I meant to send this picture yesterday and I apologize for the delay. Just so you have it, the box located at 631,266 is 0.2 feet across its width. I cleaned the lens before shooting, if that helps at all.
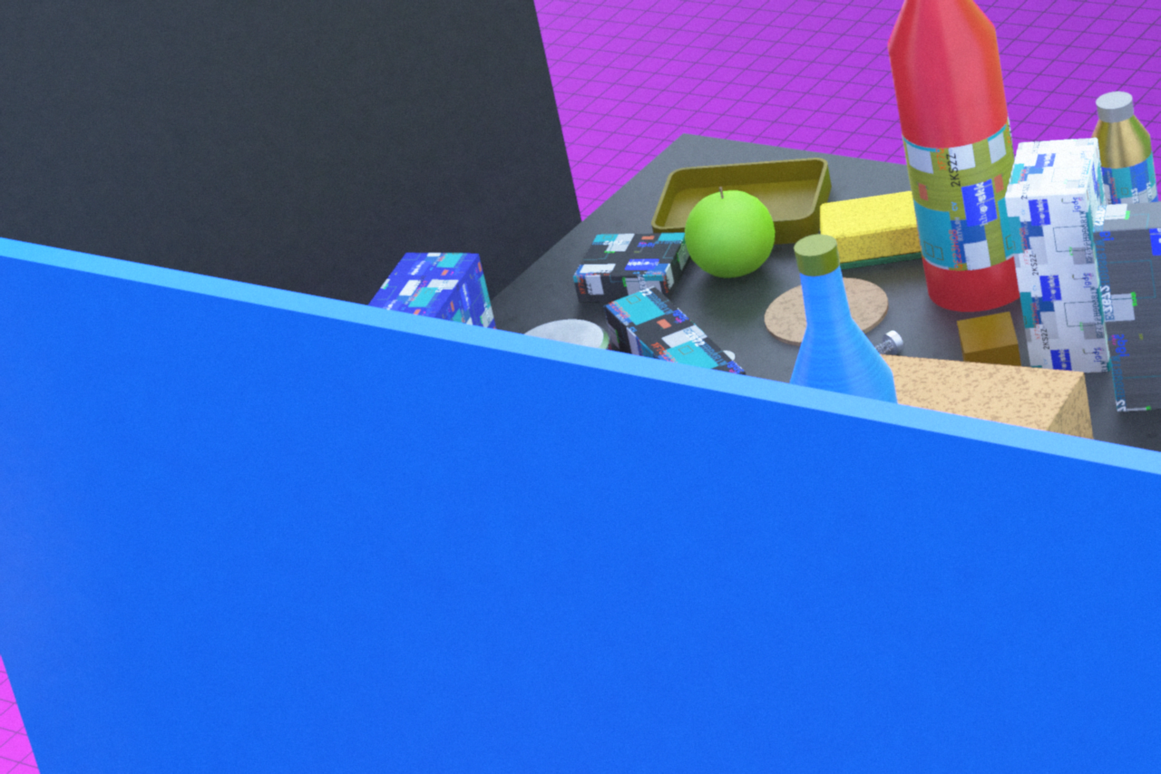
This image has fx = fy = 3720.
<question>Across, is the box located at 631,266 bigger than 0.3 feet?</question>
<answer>No.</answer>
